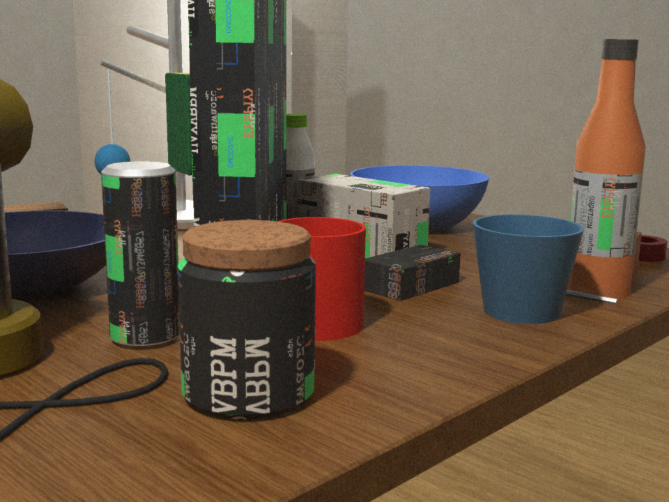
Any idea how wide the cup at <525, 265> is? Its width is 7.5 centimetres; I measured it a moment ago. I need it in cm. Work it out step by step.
Actual size = 7.5 cm, as given
No estimate is needed, so the answer is 7.5 cm.
